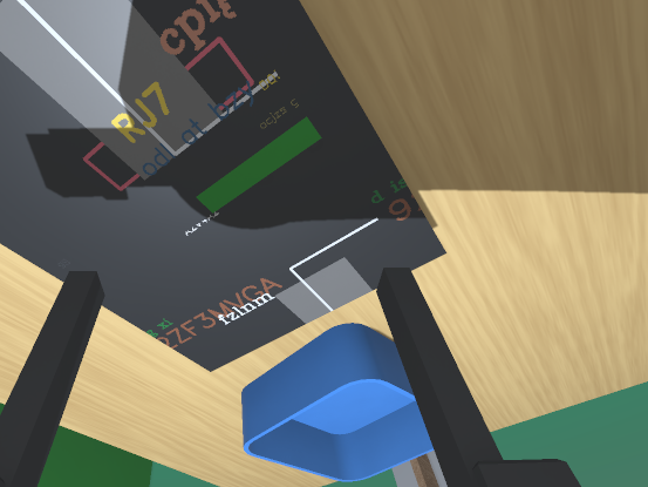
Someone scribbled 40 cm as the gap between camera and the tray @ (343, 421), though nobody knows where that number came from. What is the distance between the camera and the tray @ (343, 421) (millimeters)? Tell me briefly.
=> The tray @ (343, 421) sits about 375mm away.
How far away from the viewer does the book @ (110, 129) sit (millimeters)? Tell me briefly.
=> Depth: 137mm.
